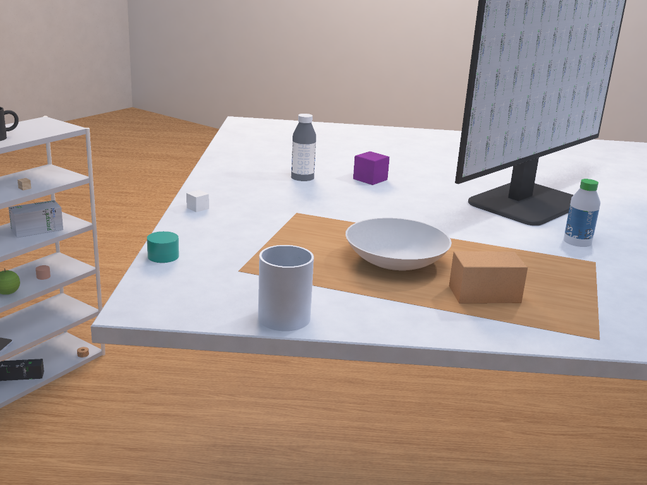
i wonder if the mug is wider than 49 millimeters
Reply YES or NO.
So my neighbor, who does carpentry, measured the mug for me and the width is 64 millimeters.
YES
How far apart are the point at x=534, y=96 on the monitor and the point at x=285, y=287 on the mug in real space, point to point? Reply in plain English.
It comes to 631 millimeters.
